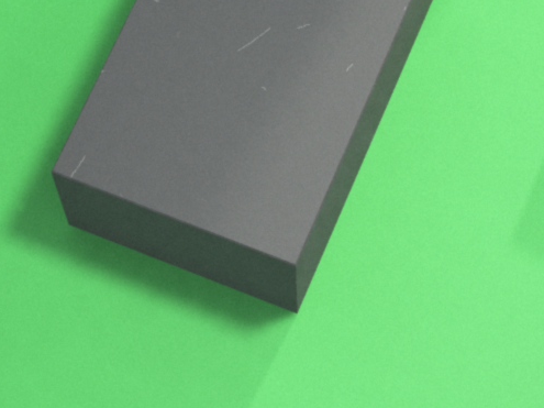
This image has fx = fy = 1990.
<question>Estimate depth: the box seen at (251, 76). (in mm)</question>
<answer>1022 millimetres.</answer>
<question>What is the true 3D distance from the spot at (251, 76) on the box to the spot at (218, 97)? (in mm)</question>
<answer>20 millimetres.</answer>
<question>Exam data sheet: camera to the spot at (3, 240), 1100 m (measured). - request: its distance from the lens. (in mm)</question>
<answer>About 1076 millimetres, going by the photo. Is 1100 m a typo?</answer>
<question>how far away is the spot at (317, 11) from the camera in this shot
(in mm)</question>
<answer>1034 millimetres.</answer>
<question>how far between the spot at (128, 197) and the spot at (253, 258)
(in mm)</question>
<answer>70 millimetres.</answer>
